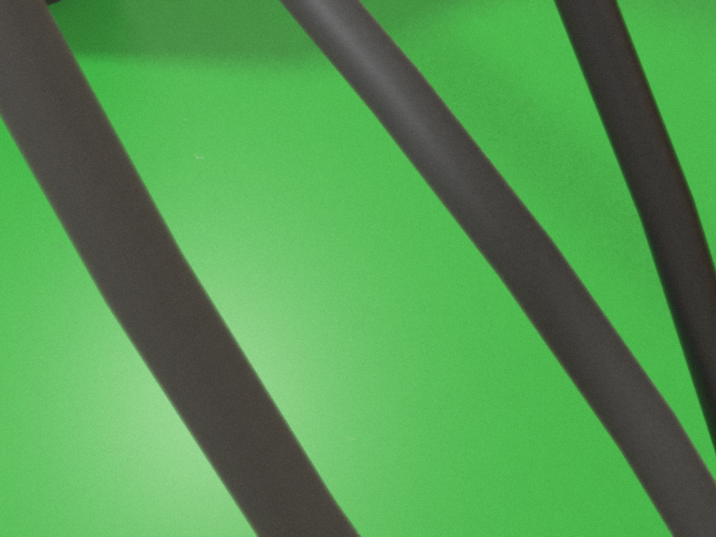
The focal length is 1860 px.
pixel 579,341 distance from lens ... 23.6 cm
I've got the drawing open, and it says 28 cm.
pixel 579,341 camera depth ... 28 cm
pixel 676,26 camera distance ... 75.4 cm
